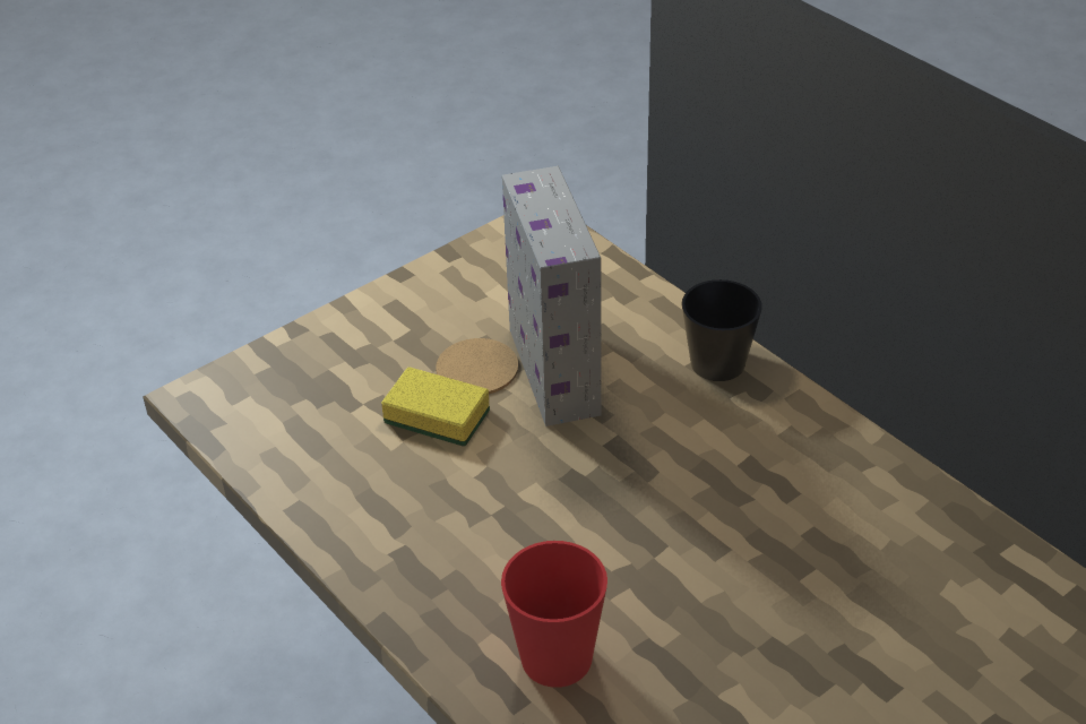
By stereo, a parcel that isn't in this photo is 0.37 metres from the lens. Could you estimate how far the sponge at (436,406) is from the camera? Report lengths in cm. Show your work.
True size ≈ 9.9 cm
Opposite edges: (388, 392), (482, 419)
Size in pixels = √((482 − 388)² + (419 − 392)²) = 98 px
Focal length ≈ 1570 px
Depth = focal length × true size / size in pixels = 1570 × 9.9 / 98 = 158.6 cm
